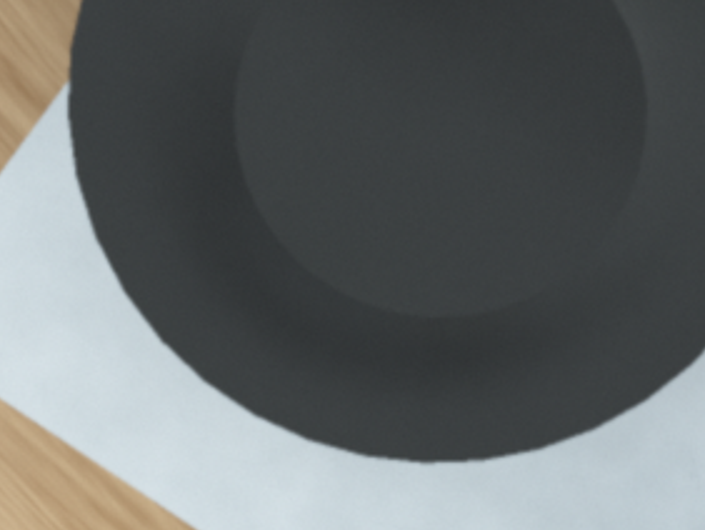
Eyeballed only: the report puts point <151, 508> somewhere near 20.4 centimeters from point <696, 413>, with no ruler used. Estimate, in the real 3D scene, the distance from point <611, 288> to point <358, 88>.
Roughly 9.7 centimeters in a straight line.
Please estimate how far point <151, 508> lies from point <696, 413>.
Roughly 18.2 centimeters.
